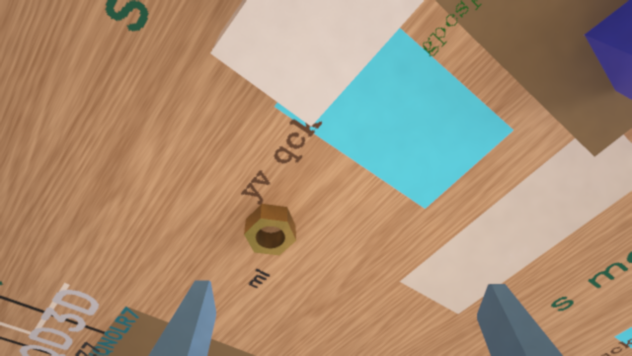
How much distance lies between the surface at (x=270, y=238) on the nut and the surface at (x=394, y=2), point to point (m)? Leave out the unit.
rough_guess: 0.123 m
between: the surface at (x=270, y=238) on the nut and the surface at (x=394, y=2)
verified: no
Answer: 0.146
